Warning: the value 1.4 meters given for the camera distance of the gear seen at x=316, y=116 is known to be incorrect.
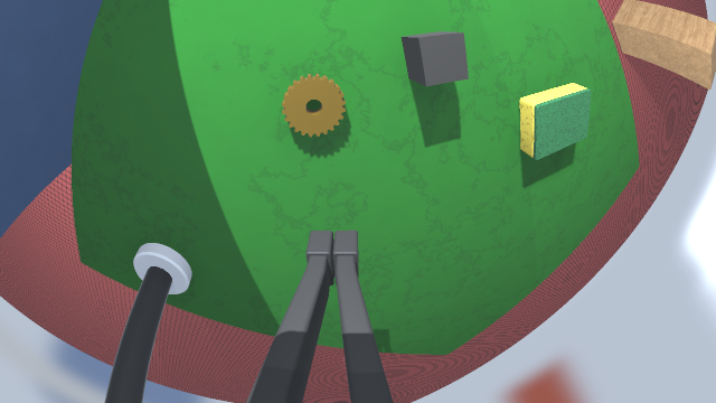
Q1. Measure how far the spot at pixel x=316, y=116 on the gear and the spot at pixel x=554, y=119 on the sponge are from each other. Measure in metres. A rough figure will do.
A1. 0.27

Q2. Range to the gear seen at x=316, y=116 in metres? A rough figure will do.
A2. 0.22

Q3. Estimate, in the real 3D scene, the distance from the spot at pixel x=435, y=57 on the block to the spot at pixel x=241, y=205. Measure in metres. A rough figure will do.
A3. 0.24

